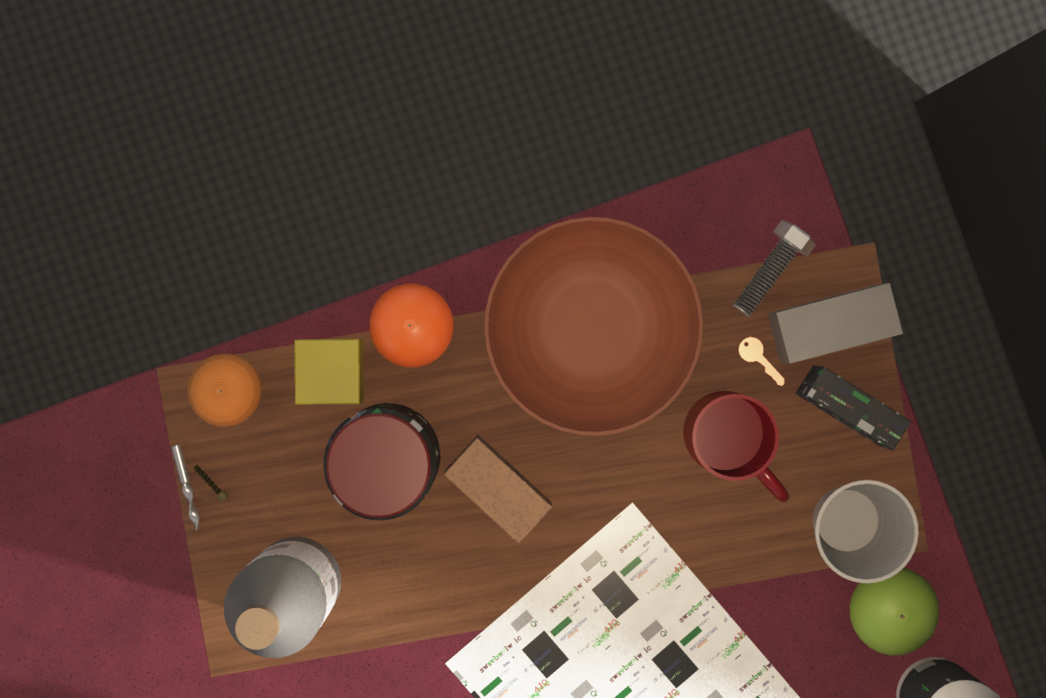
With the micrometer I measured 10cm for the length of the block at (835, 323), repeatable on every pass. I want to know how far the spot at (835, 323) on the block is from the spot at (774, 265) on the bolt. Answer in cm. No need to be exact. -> 8
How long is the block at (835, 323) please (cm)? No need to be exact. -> 10
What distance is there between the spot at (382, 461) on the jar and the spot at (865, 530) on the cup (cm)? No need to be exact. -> 42
